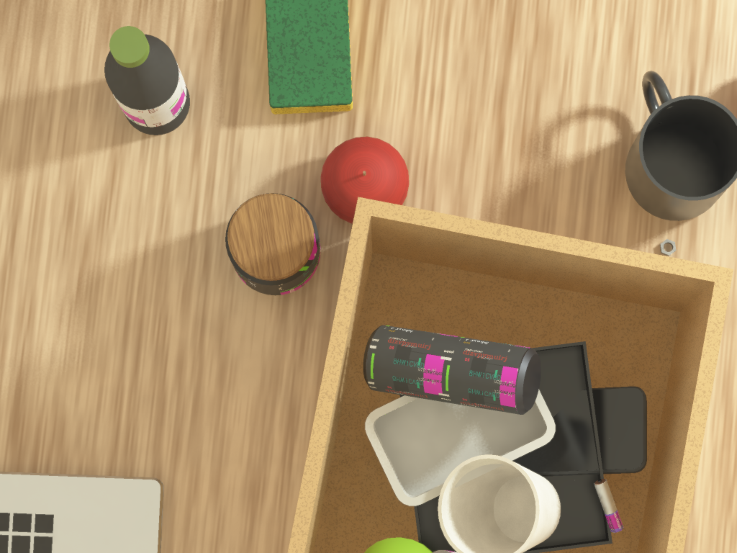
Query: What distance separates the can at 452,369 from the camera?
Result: Looks like 1.85 m.
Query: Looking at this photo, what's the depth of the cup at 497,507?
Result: Around 1.94 m.
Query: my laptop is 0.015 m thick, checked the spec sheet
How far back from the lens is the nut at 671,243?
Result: 2.07 m or so.
